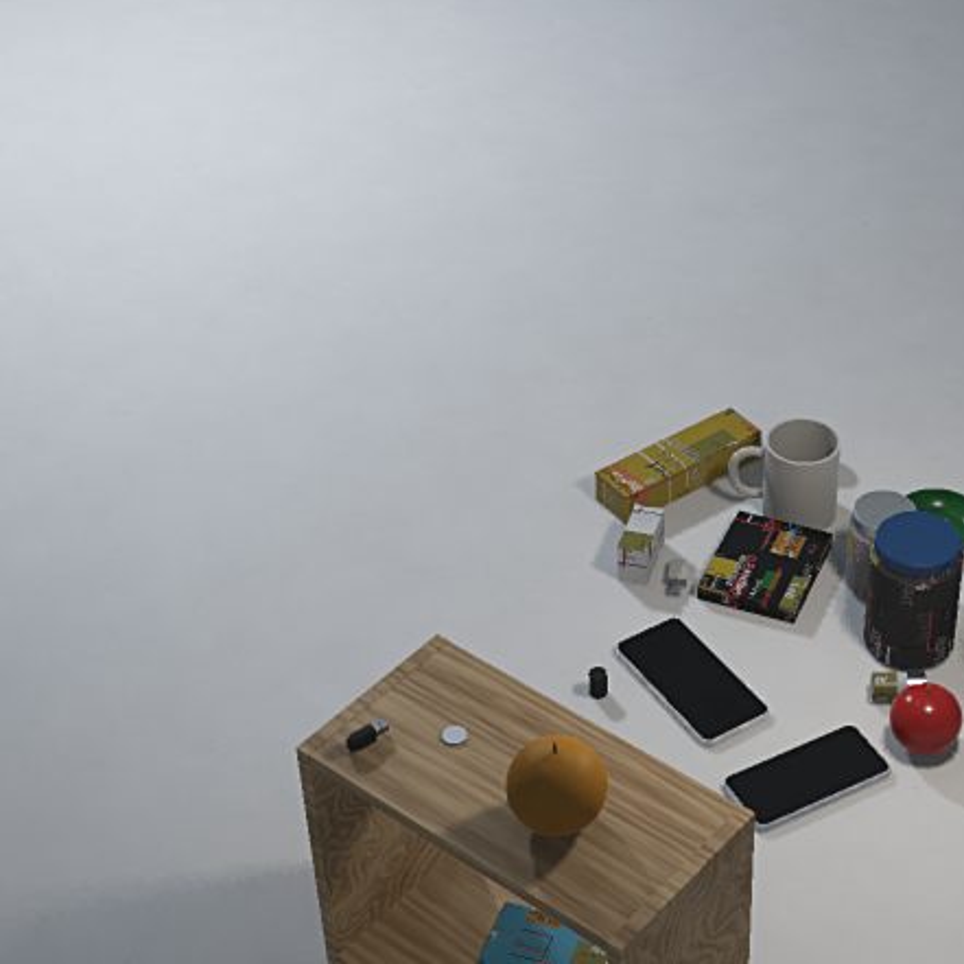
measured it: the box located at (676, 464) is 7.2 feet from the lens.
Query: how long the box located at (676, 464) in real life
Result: 0.6 feet
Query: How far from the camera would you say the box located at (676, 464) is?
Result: 7.2 feet
